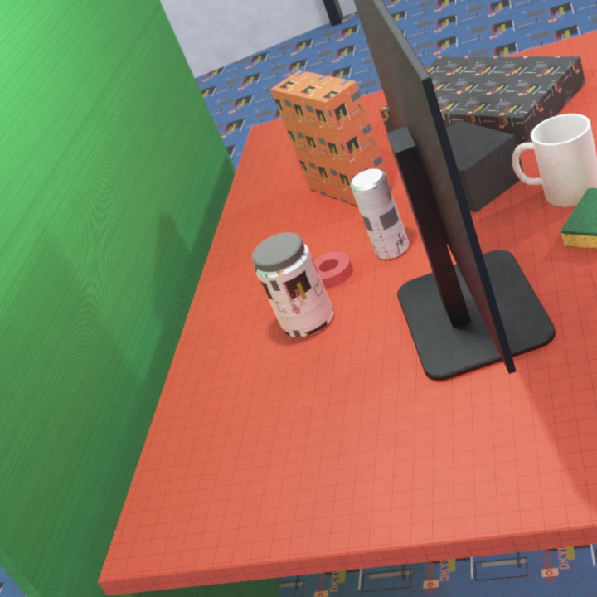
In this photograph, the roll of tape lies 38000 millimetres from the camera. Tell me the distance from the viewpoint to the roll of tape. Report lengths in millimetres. That 38000 millimetres doesn't fit this picture. I'd estimate 1402 millimetres.
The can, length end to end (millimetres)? 140 millimetres.
